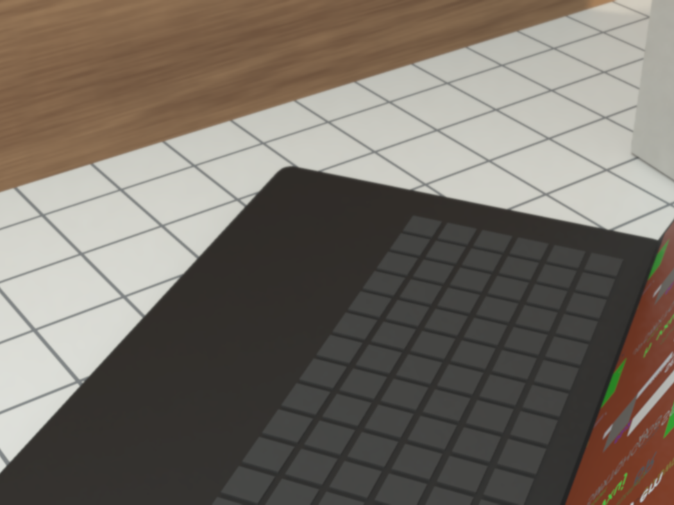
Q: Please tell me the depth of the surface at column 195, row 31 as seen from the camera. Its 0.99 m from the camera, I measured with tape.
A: 0.99 m.
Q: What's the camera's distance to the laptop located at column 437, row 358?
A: 0.749 m.
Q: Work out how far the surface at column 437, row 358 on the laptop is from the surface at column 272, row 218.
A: 0.191 m.
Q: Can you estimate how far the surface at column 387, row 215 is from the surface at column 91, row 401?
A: 0.269 m.
